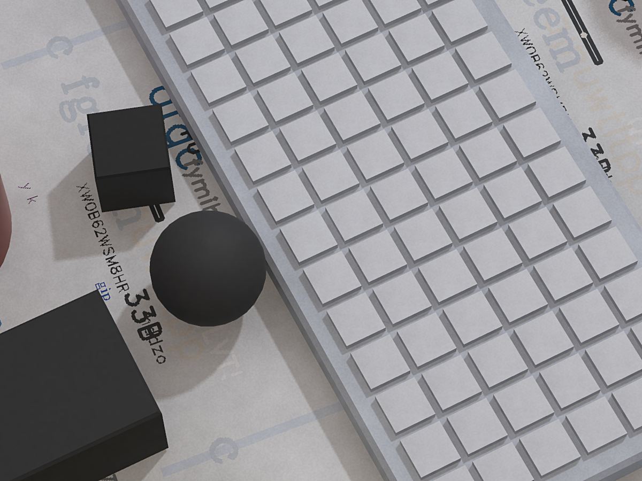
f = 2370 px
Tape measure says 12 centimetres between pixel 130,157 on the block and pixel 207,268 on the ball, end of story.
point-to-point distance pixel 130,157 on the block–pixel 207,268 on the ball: 12 centimetres
